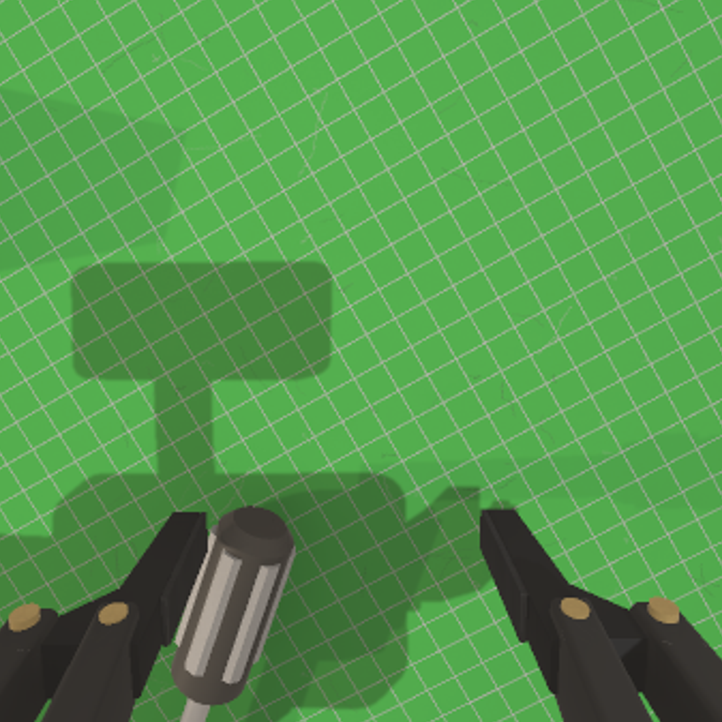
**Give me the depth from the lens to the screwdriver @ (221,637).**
14.2 cm

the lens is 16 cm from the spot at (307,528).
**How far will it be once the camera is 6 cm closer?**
10 cm

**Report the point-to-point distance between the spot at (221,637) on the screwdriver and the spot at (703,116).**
17.7 cm

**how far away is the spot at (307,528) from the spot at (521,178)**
11.1 cm

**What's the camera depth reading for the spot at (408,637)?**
16.7 cm

